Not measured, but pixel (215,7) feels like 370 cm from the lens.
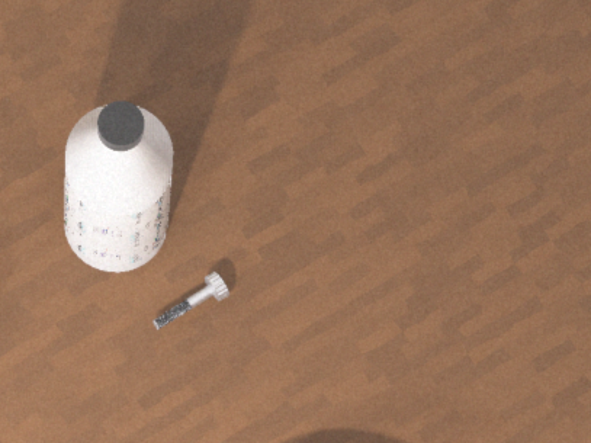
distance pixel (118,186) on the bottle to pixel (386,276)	25 cm.
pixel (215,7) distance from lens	358 cm.
